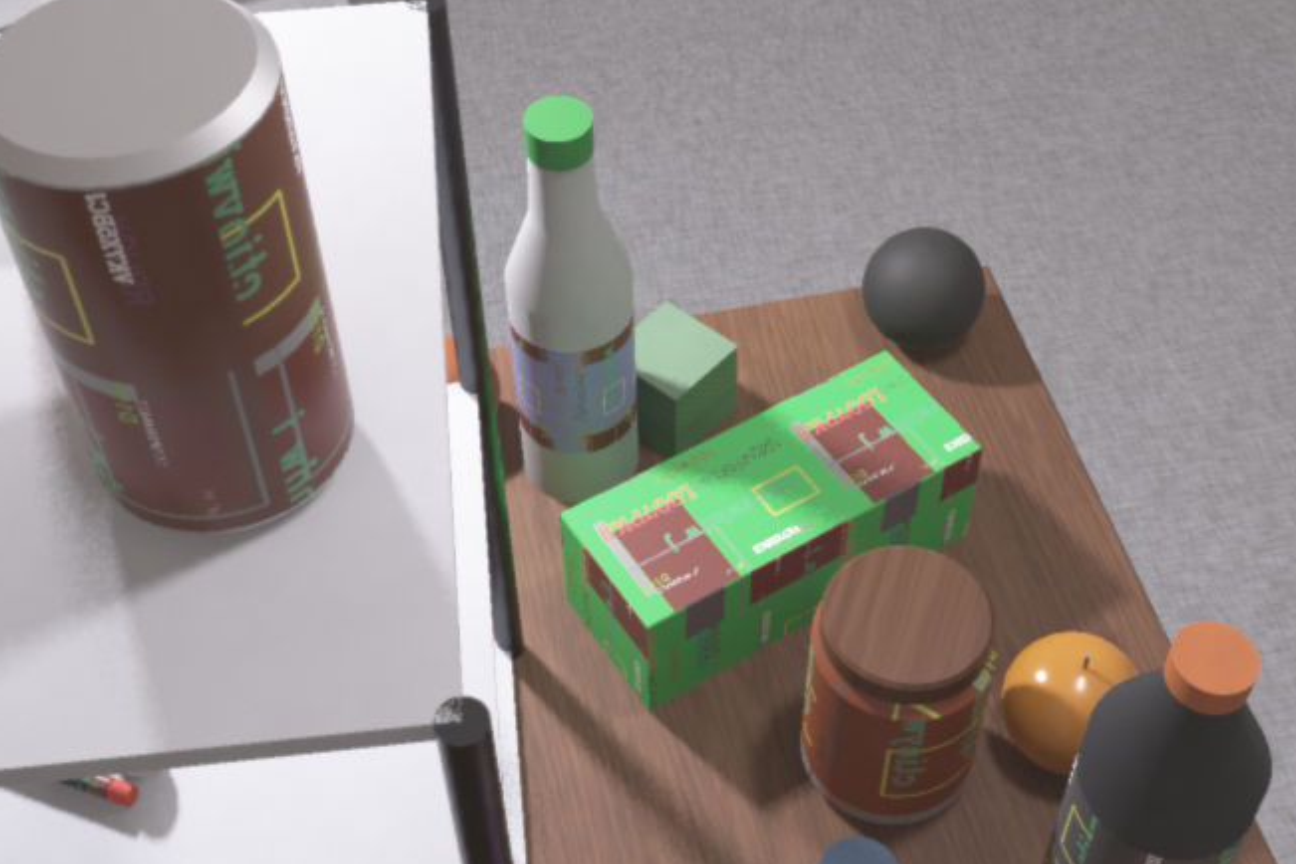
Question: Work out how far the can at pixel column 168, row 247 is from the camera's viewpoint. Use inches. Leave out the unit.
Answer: 14.7

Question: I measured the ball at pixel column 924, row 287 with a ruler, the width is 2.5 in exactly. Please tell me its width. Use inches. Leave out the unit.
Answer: 2.5

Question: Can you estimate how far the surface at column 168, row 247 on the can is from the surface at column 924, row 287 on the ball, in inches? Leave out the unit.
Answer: 24.6

